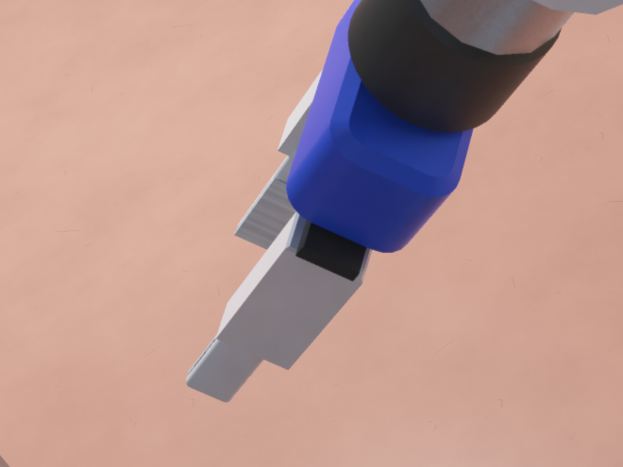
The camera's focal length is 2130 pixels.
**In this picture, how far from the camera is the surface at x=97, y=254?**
125.8 cm

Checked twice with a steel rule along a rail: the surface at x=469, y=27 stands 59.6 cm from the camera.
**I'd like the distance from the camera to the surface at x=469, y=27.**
59.6 cm

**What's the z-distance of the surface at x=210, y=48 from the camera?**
136.2 cm

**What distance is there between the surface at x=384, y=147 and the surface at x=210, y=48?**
74.3 cm

